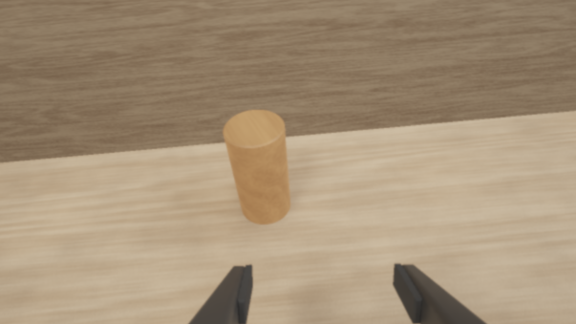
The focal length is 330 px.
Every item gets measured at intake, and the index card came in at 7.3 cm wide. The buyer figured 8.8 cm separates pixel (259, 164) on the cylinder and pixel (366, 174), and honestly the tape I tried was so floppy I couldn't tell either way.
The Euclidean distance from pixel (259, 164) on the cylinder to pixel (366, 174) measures 8.9 cm.
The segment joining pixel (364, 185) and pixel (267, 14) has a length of 41.5 cm.
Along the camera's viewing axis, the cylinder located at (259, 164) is 16.2 cm out.
